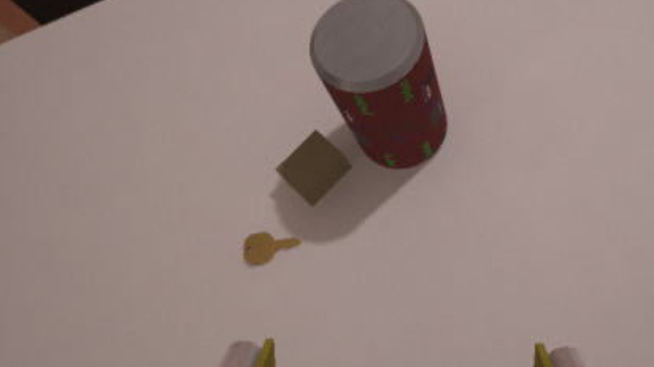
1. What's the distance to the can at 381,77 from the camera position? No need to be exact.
roughly 33 centimetres
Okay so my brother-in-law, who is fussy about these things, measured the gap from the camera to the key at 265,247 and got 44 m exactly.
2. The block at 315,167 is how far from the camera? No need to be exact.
roughly 43 centimetres
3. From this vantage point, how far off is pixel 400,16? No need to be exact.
roughly 34 centimetres
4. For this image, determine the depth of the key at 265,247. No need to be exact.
That 44 m doesn't fit this picture. I'd estimate 44 centimetres.
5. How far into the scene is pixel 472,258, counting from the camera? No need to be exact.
roughly 40 centimetres
